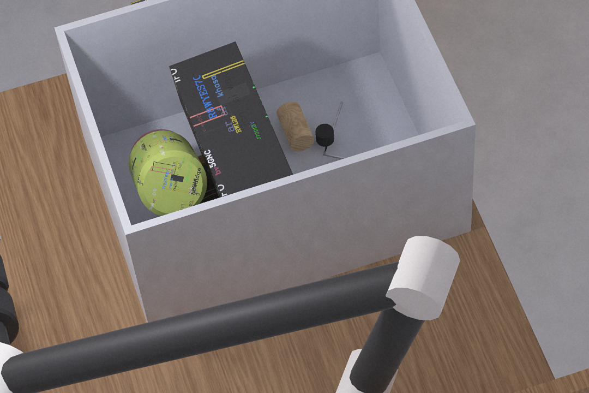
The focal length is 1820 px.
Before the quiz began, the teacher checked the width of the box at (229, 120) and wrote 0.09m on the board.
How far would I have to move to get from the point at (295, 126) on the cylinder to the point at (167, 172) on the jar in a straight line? I get 0.28m.
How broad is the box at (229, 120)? 0.09m wide.
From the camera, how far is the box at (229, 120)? 2.2m.
